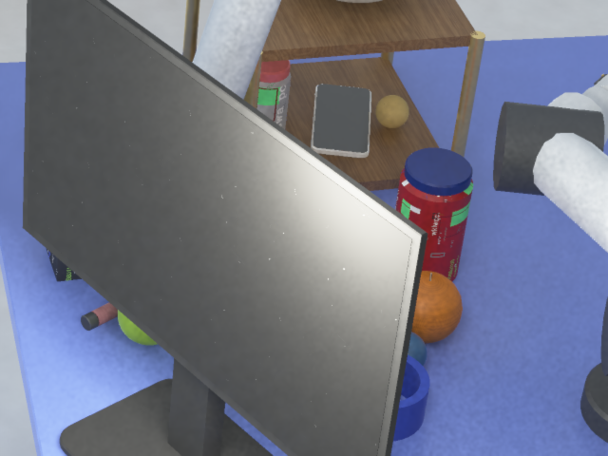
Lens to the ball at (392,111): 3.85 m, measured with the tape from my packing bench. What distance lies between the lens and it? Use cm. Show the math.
Distance ≈ 385.0 cm (given)
There's nothing to calculate: the depth is 385.0 cm.
